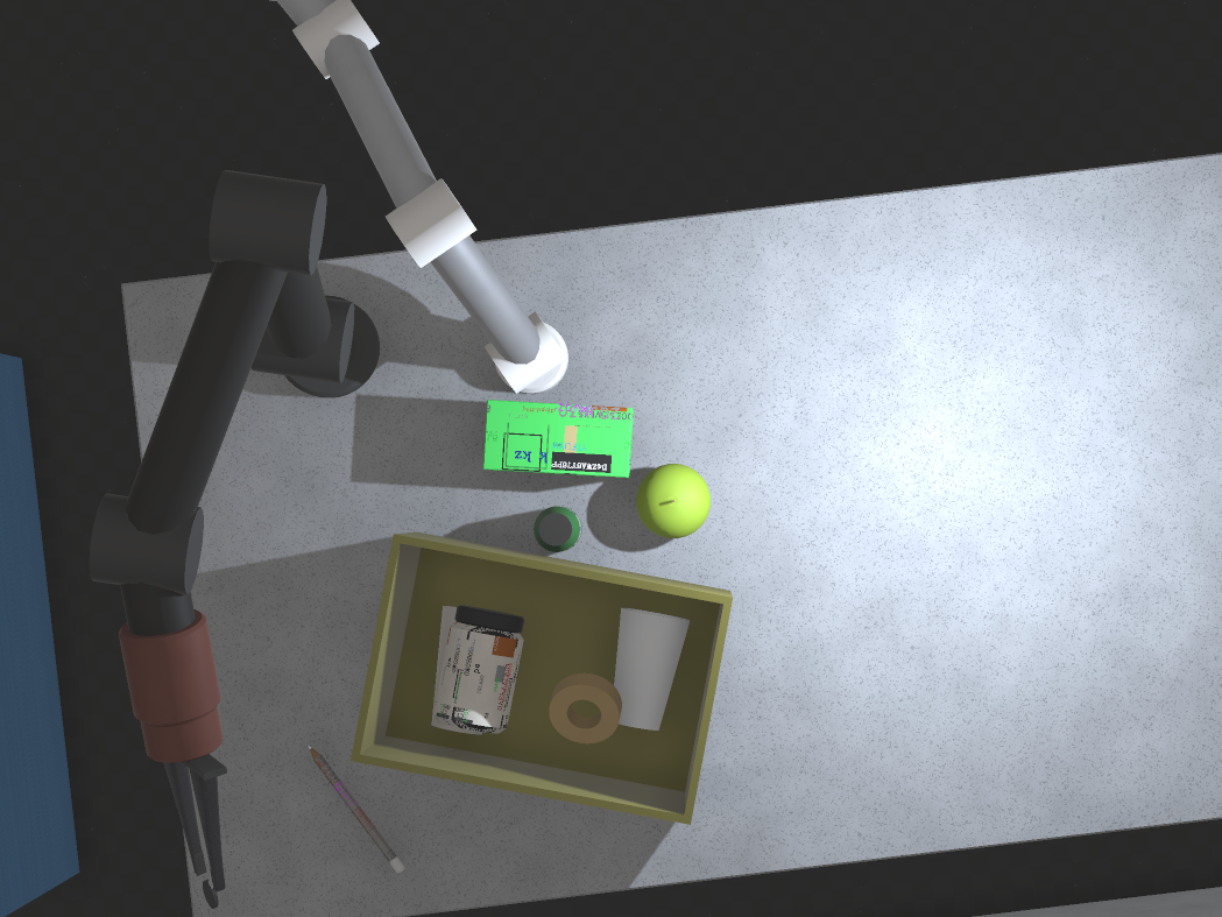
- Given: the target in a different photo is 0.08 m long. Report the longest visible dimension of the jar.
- roughly 0.11 m
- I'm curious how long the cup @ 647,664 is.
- roughly 0.11 m
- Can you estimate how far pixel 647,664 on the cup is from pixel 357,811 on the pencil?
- roughly 0.31 m
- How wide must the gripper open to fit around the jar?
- roughly 0.07 m
